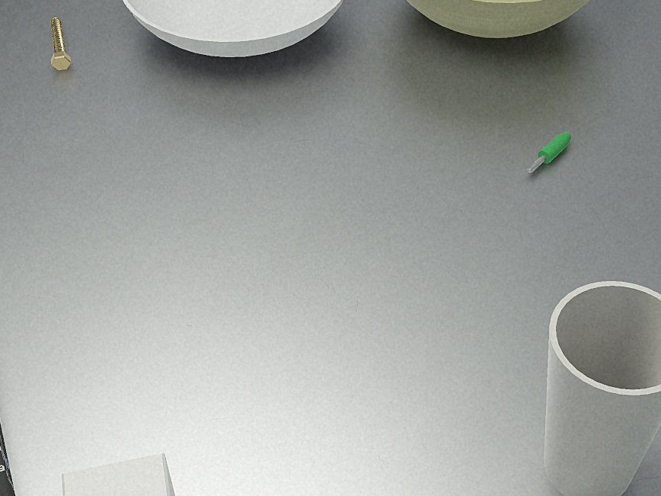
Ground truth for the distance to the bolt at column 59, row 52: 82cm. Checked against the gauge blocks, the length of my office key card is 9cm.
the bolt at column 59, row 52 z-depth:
82cm.
